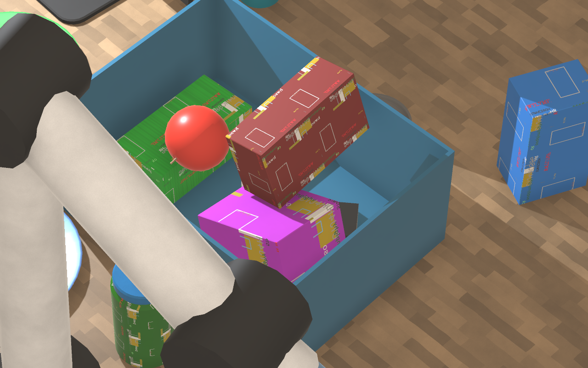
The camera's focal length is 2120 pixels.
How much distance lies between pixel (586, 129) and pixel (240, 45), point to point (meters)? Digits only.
0.46

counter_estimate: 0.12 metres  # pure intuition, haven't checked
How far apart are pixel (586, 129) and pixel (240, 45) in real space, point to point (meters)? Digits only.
0.46

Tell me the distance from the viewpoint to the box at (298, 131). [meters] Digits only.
2.49

